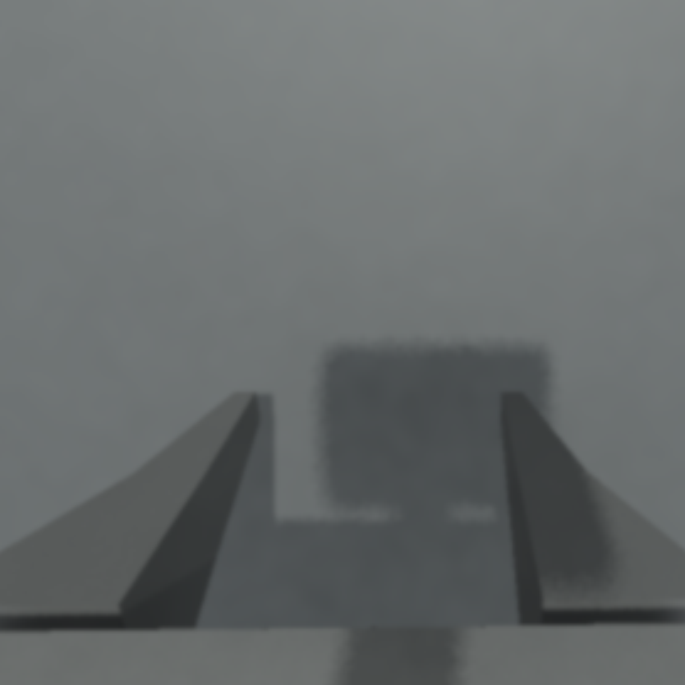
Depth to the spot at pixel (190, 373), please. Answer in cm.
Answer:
About 18.5 cm.
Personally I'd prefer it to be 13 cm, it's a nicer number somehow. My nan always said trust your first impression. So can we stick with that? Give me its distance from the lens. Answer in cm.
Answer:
I'd estimate 18.5 cm.
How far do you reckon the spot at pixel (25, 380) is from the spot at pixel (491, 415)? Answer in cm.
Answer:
They're about 13.4 cm apart.
